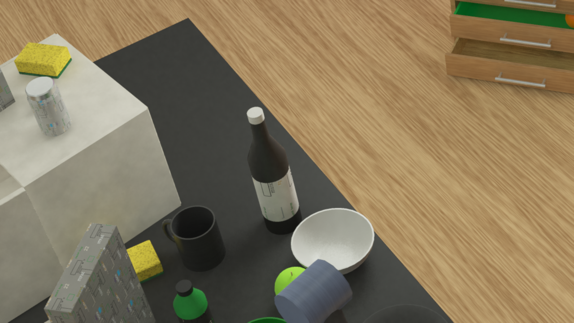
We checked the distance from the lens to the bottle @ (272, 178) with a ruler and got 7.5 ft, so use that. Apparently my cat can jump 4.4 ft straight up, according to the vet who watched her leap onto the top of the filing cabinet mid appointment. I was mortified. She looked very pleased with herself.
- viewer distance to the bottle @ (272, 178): 7.5 ft
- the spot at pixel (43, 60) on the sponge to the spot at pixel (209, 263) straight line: 1.8 ft
